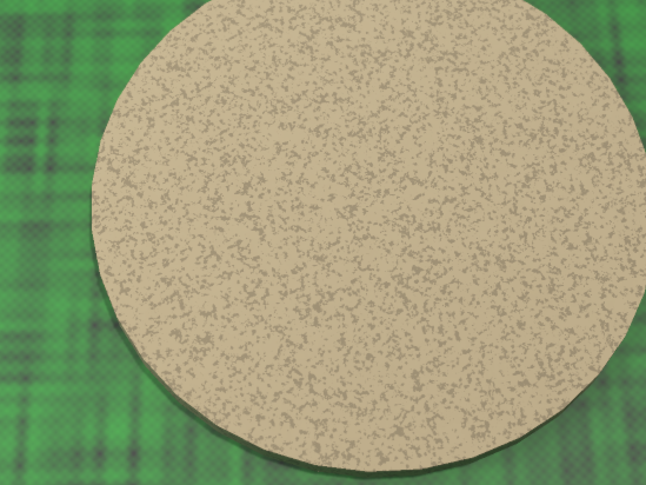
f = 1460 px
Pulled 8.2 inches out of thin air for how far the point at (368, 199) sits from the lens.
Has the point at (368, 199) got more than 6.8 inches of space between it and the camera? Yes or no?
yes

